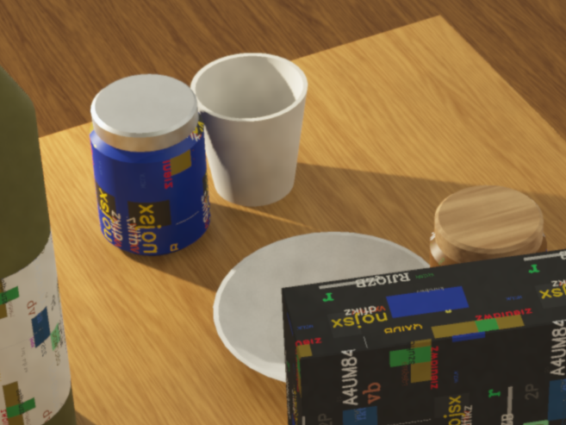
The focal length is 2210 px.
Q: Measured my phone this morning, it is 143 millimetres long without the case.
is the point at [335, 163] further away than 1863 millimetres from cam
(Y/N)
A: N.
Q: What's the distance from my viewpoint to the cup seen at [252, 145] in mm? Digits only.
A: 1437
